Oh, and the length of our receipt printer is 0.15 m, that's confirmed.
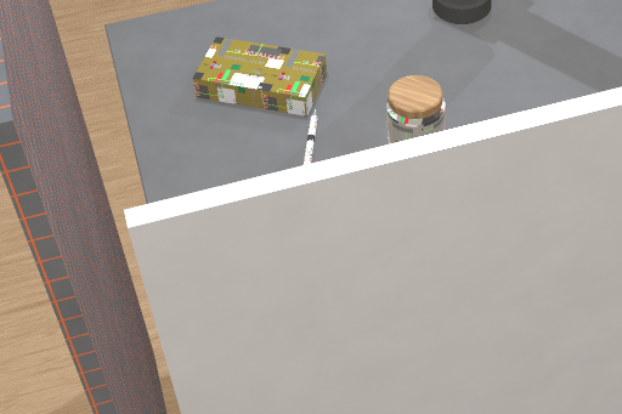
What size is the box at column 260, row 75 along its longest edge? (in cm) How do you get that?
Depth: about 164.0 cm
Opposite edges: (199, 65), (321, 86)
Size in the image = sqrt((321 - 199)^2 + (86 - 65)^2) = 124 px
Focal length: about 1220 px
True size = depth * size in the image / focal length = 164.0 * 124 / 1220 = 16.7 cm
